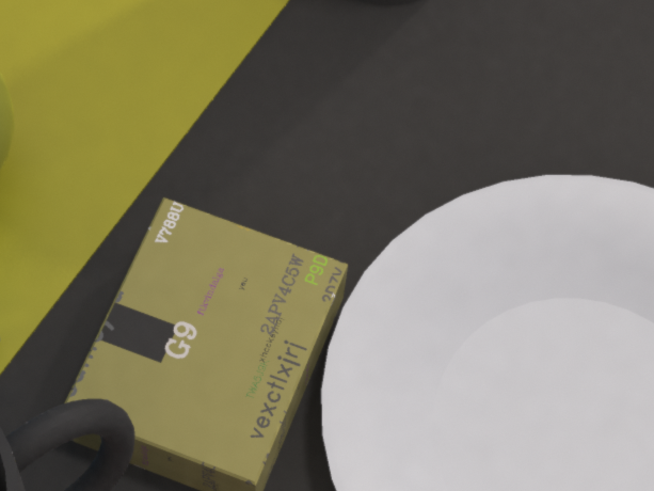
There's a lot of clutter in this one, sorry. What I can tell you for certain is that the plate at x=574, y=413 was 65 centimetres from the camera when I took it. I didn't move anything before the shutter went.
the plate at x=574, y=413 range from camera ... 65 centimetres
